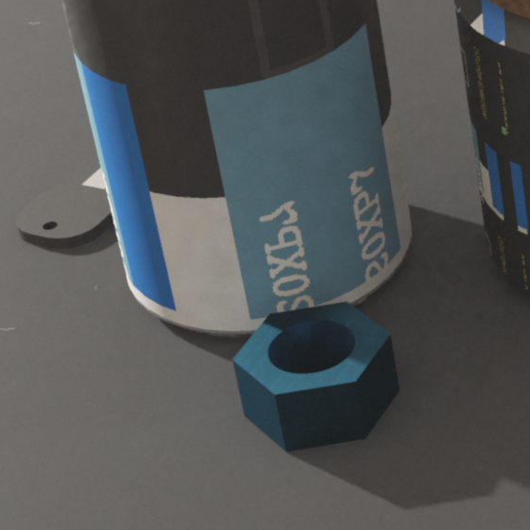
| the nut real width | 0.04 meters |
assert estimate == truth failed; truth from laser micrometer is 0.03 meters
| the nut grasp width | 0.03 meters |
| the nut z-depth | 0.43 meters |
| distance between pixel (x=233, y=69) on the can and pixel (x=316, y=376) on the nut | 0.06 meters |
